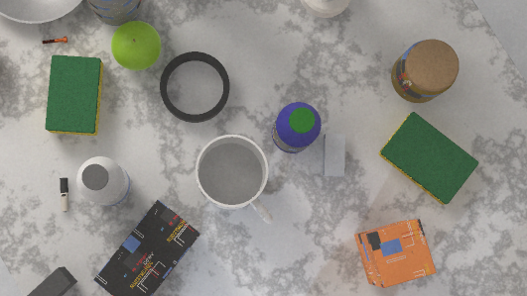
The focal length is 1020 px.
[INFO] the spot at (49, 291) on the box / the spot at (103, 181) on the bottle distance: 193 mm
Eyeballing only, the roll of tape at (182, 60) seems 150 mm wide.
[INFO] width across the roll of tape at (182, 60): 90 mm
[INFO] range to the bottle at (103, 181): 1175 mm
